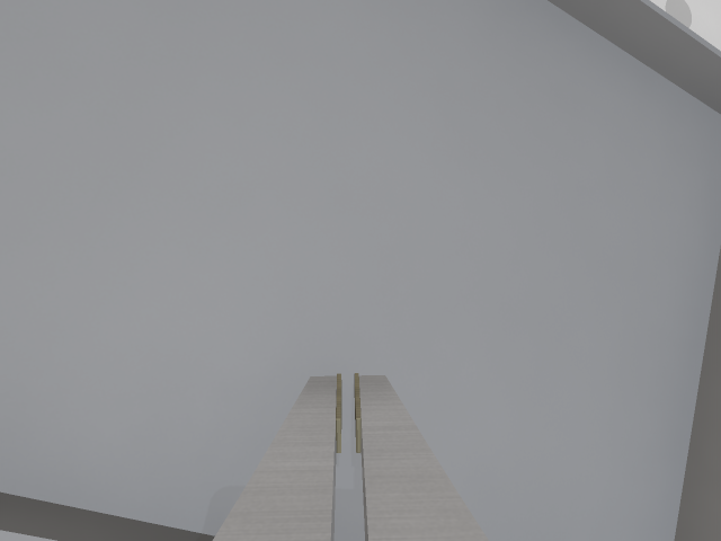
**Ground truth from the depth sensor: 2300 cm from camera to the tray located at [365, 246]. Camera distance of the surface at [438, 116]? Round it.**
15 cm

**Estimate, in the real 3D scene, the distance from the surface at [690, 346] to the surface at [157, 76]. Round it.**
19 cm

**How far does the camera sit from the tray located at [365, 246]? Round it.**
That 2300 cm doesn't fit this picture. I'd estimate 14 cm.

